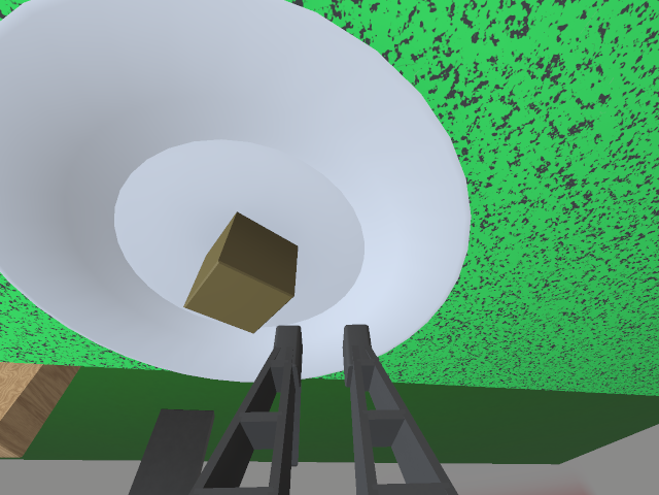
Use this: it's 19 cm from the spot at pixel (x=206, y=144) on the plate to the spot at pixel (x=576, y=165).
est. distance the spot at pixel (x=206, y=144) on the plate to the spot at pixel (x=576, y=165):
19 cm
